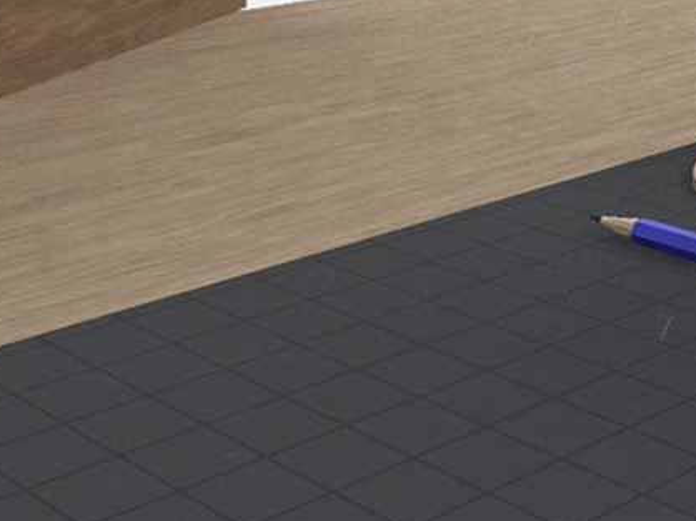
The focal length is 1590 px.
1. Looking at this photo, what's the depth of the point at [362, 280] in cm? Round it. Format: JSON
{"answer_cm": 46}
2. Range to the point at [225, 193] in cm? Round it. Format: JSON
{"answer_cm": 362}
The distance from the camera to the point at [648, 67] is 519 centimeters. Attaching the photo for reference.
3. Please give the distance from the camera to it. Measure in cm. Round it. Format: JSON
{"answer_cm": 519}
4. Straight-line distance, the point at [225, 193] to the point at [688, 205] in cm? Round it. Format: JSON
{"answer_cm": 338}
